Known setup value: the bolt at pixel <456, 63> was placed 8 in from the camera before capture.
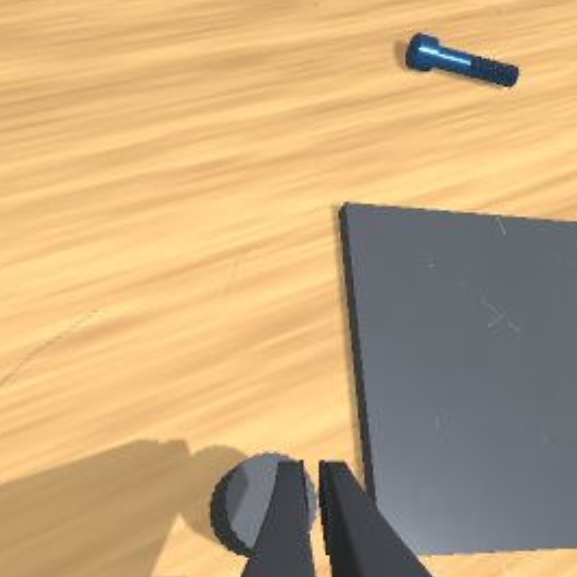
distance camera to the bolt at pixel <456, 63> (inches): 8
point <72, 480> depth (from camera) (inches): 5.6
